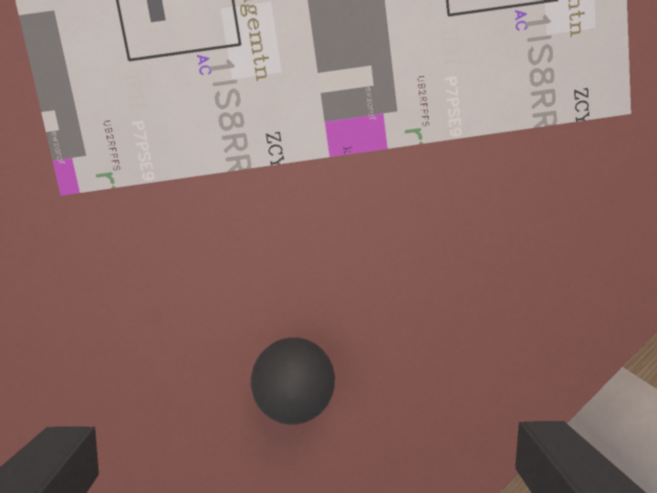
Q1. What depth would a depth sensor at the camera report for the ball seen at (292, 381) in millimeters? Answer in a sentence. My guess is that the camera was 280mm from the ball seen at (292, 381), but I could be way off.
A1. The z-distance from the camera to the ball seen at (292, 381) is 225mm.

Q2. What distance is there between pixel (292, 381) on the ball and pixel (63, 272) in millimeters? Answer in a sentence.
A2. As the crow flies, pixel (292, 381) on the ball to pixel (63, 272) is 135mm.

